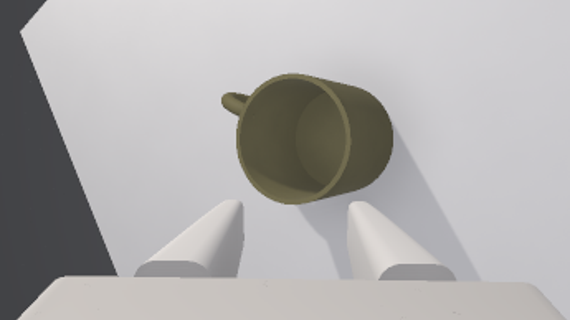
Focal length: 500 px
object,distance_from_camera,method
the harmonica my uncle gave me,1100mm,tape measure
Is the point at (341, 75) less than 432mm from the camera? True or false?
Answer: True.
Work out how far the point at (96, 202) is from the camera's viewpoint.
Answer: Approx. 506mm.
